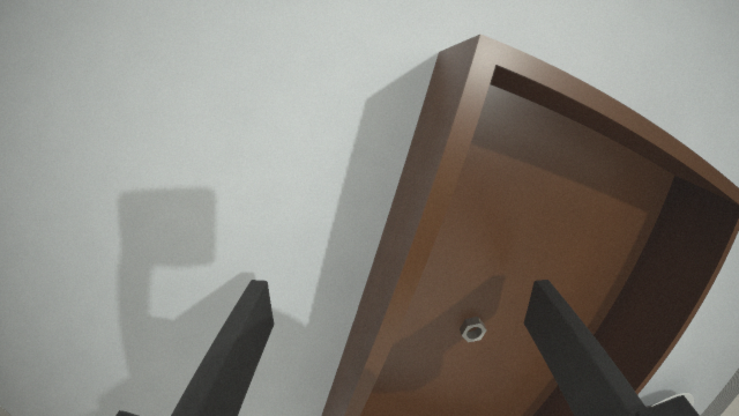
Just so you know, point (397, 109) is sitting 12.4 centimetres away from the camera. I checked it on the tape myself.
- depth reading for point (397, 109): 12.4 centimetres
